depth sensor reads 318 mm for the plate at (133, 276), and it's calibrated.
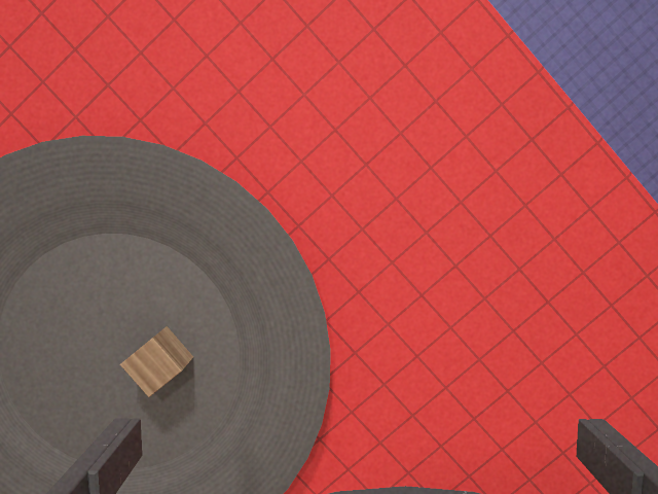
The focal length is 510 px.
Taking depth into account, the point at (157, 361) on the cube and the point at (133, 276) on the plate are 57 mm apart.
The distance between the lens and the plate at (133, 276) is 318 mm.
